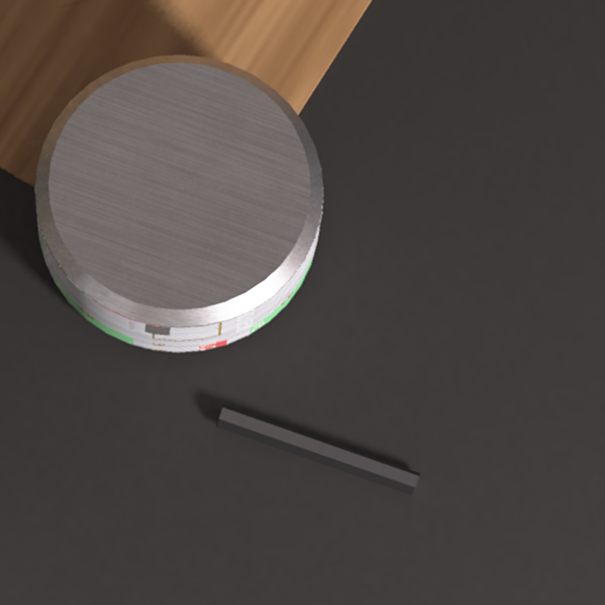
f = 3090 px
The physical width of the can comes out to 84 mm.
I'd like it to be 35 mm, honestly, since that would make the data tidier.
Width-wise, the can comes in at 84 mm.
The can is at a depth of 907 mm.
